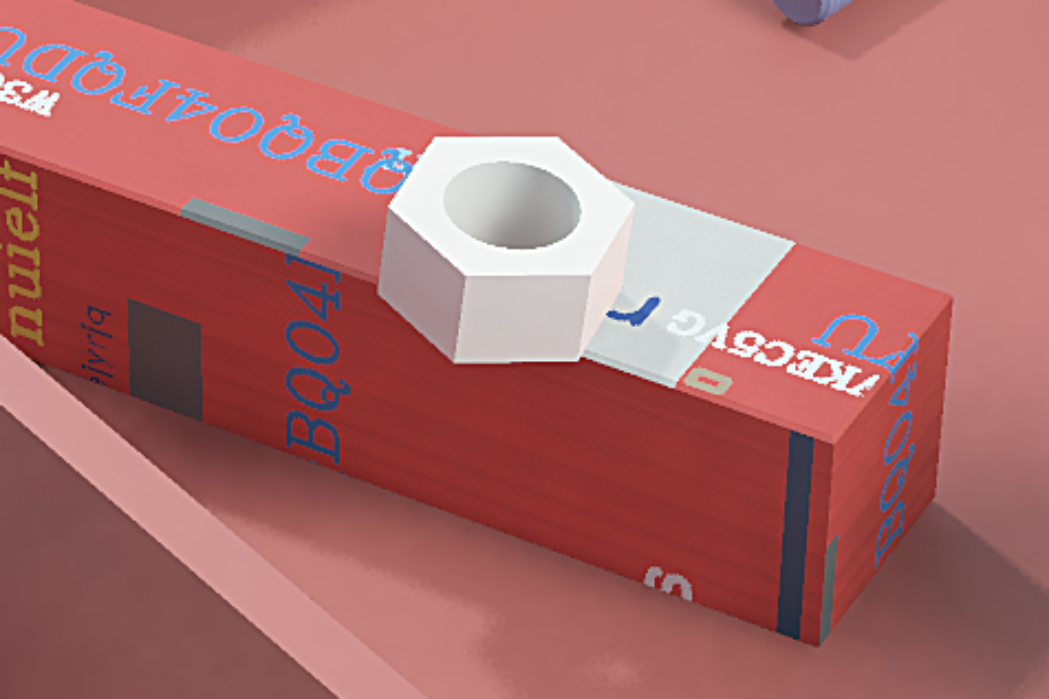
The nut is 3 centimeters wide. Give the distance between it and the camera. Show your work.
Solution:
Real size = 3.0 cm, as given
Opposite edges: (386, 235), (625, 265)
Apparent size = √((625 − 386)² + (265 − 235)²) = 241 px
Focal length ≈ 5330 px
Distance from the camera = focal length × real size / apparent size = 5330 × 3.0 / 241 = 66.3 cm
